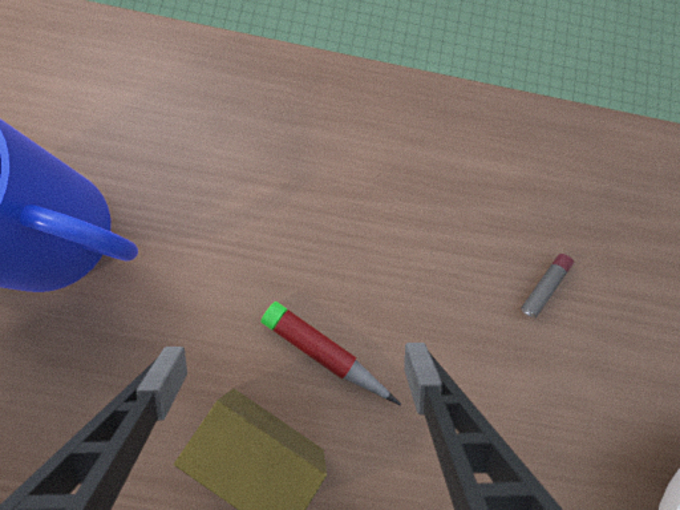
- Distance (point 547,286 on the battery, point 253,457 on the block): 8 in
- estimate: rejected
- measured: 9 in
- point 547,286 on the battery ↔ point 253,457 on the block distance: 9 in
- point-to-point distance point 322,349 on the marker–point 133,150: 8 in
